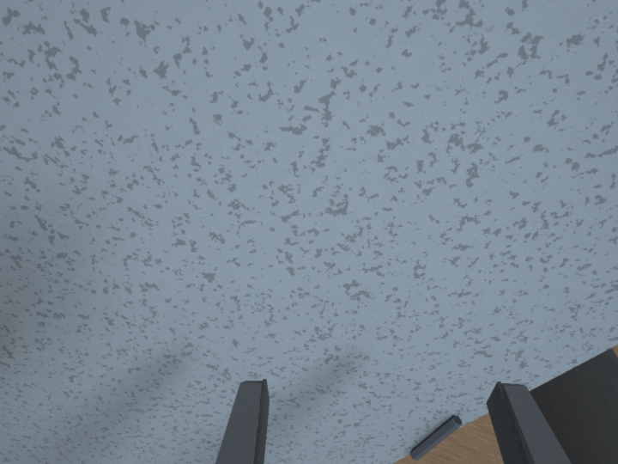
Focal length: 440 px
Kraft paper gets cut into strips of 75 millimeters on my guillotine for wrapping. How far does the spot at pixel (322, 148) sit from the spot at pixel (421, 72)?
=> Approx. 33 millimeters.
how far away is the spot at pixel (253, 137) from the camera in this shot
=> Approx. 124 millimeters.
